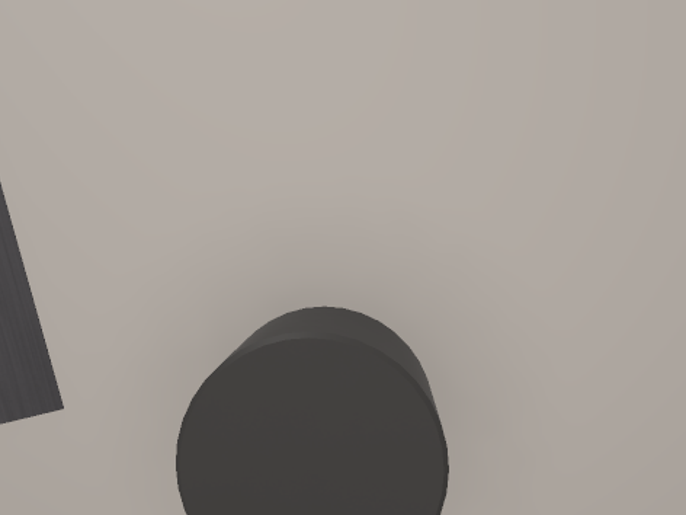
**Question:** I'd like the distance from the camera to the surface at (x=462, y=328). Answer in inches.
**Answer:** About 7.5 inches.

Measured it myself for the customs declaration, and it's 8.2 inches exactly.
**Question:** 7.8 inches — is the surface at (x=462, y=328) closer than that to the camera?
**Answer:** No.

